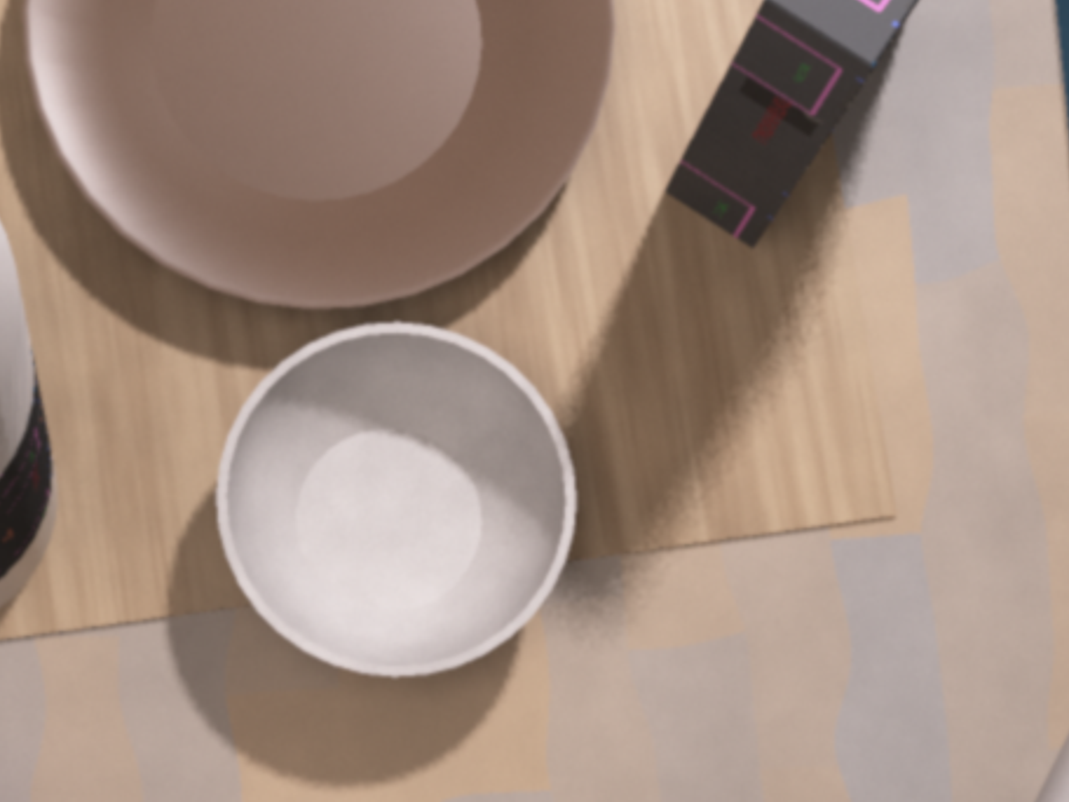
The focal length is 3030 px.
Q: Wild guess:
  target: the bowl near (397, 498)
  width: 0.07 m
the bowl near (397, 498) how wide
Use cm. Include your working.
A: Depth ≈ 93.1 cm
Endpoints: (270, 374), (522, 626)
Size in pixels = √((522 - 270)² + (626 - 374)²) = 356 px
Real size = depth · size in pixels / focal length = 93.1 · 356 / 3030 = 10.9 cm
